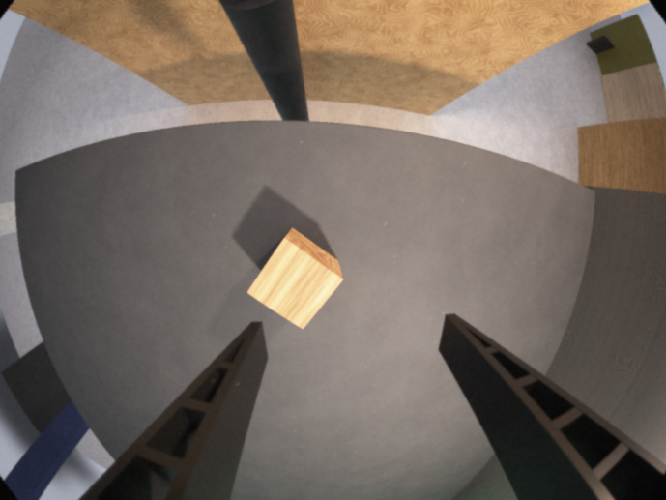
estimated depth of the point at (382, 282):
273 millimetres
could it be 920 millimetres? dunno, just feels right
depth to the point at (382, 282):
273 millimetres
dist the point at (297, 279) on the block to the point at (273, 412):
251 millimetres
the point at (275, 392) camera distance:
302 millimetres
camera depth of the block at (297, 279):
205 millimetres
